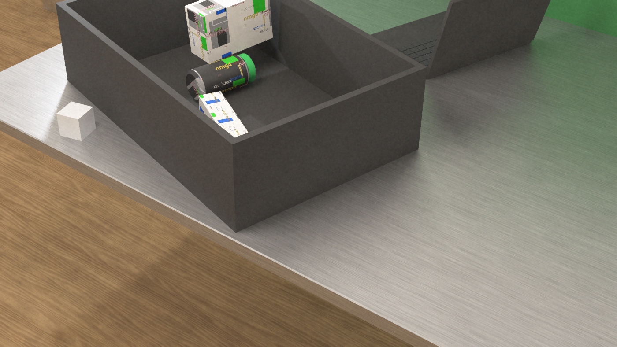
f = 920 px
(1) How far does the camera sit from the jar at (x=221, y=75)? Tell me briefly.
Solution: 5.8 ft or so.
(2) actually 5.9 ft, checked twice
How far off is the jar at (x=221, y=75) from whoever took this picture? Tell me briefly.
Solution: Based on your figure, 5.9 ft.
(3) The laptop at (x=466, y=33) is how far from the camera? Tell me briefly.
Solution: The depth is 6.1 ft.
